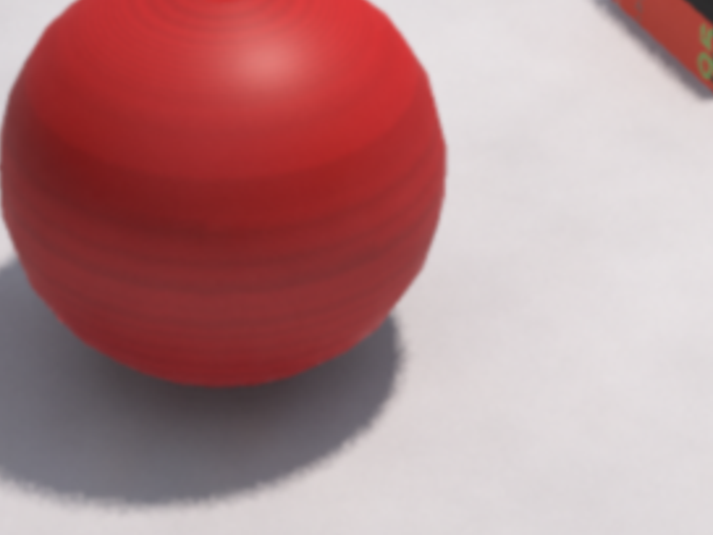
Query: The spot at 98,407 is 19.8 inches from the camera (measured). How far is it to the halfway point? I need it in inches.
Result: 9.9 inches
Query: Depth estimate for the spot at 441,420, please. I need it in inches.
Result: 19.7 inches
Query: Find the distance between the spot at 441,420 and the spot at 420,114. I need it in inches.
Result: 2.3 inches
